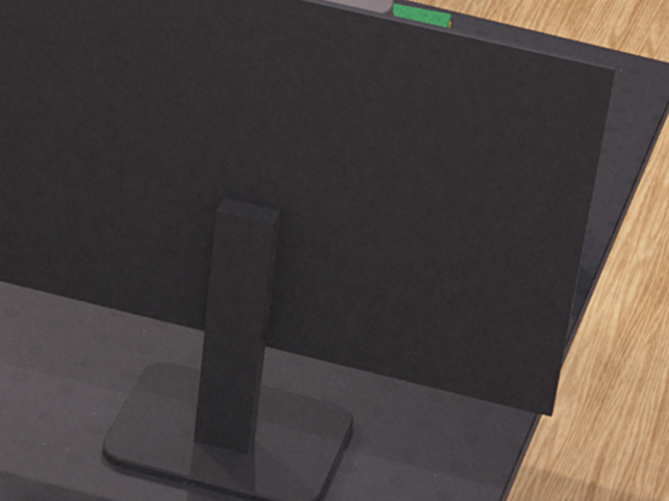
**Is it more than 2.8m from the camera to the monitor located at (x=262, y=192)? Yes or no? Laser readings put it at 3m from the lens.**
yes

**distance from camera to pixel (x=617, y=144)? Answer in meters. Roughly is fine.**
approx. 3.8m

